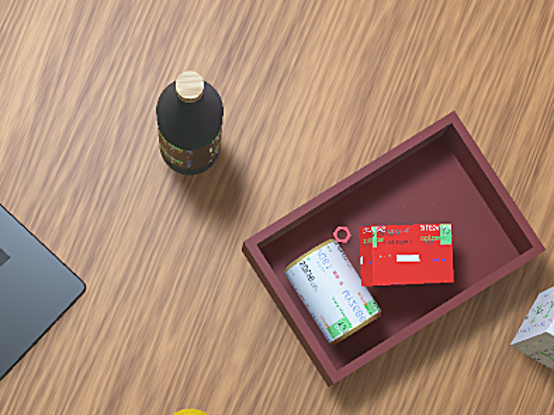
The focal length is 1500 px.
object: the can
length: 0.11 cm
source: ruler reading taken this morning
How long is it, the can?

That 0.11 cm doesn't fit this picture. I'd estimate 0.11 m.

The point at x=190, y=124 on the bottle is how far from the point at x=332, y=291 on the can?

0.28 m.

